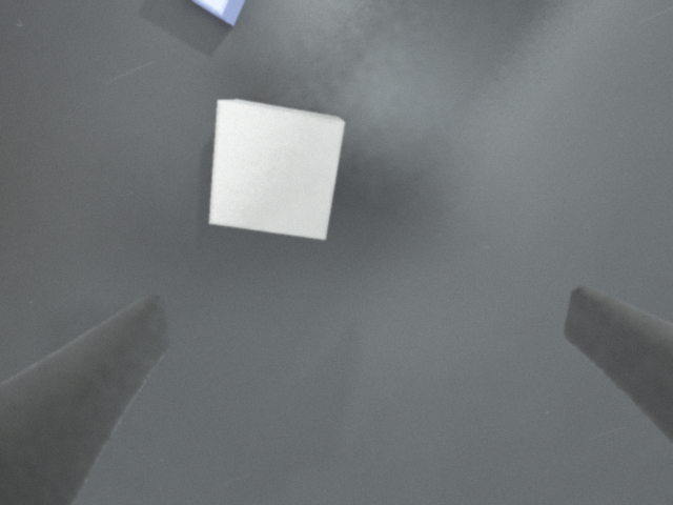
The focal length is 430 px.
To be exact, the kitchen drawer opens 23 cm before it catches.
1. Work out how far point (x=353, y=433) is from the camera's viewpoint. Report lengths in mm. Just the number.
273
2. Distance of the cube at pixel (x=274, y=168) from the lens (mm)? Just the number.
166
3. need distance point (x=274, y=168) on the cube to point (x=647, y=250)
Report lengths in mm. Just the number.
213
